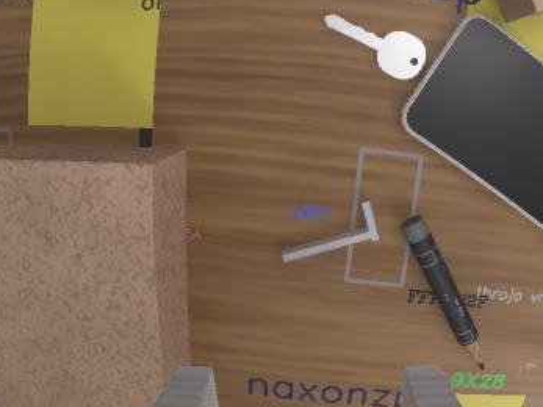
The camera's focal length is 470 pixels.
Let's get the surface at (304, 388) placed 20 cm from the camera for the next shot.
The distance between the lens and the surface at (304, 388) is 28 cm.
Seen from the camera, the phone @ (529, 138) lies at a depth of 22 cm.
